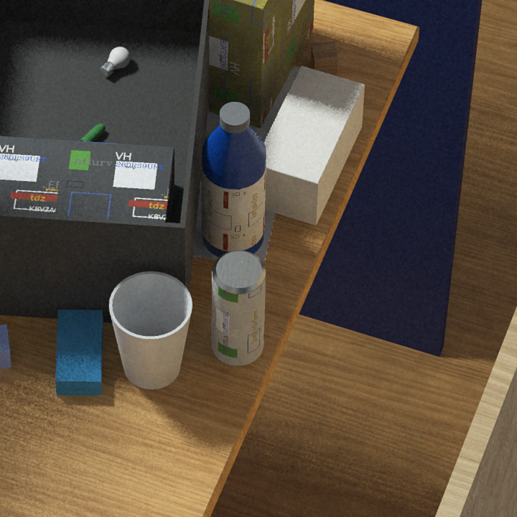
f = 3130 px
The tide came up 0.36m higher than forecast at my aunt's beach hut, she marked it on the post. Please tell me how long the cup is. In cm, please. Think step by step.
Distance ≈ 312.9 cm
Endpoints: (134, 384), (157, 272)
Size in the image = √((157 − 134)² + (384 − 272)²) = 114 px
Real size = distance × size in the image / focal length = 312.9 × 114 / 3130 = 11.4 cm
